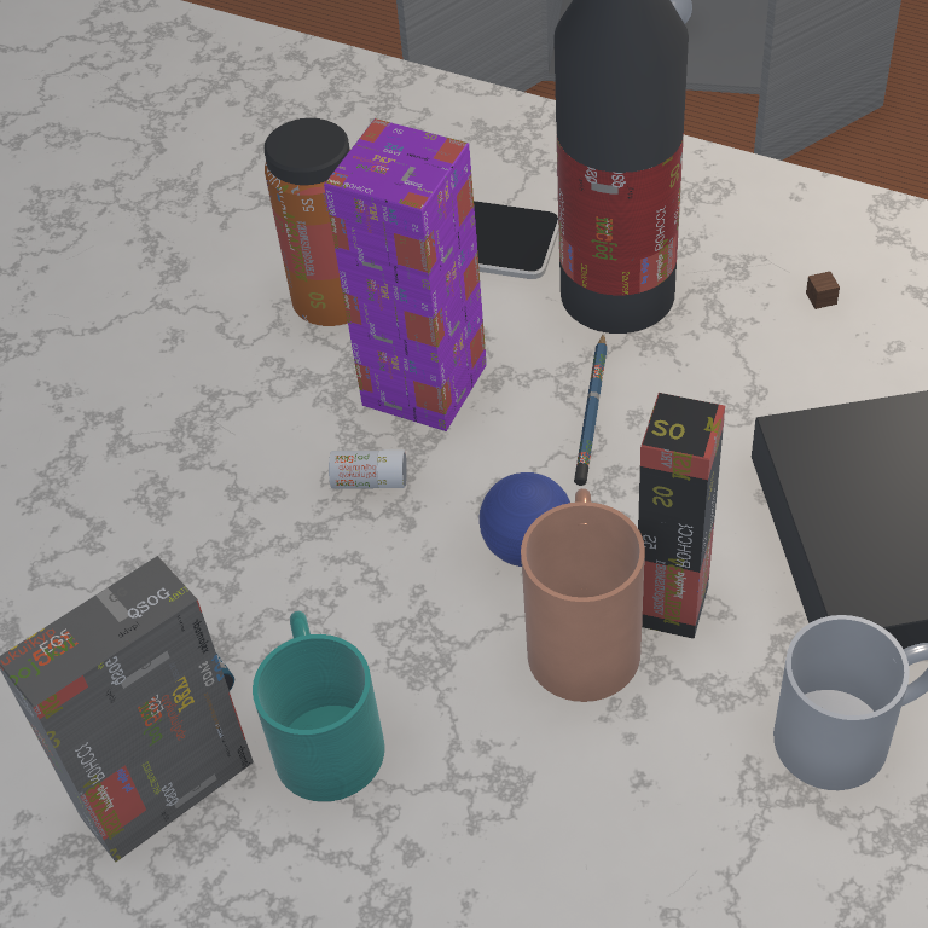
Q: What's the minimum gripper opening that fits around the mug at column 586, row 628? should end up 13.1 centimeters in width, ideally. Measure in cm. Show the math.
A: Depth ≈ 92.0 cm
Endpoints: (523, 595), (642, 595)
Size in the image = 642 − 523 = 119 px
Focal length ≈ 1580 px
Physical size = depth × size in the image / focal length = 92.0 × 119 / 1580 = 6.9 cm
